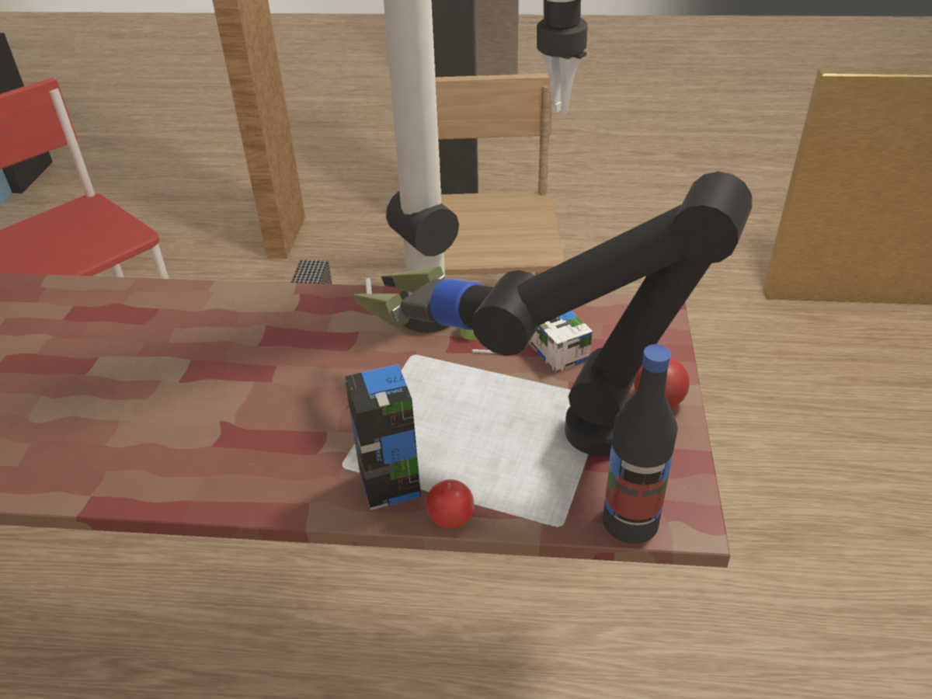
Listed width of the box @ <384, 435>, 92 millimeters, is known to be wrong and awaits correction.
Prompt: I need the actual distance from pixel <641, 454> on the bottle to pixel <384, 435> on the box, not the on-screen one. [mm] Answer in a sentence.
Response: It's about 325 millimeters.

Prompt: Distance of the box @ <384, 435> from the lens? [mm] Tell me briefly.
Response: Around 1094 millimeters.

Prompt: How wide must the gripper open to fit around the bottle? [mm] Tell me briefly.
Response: Probably around 74 millimeters.

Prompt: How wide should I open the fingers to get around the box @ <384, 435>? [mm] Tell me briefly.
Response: About 79 millimeters.

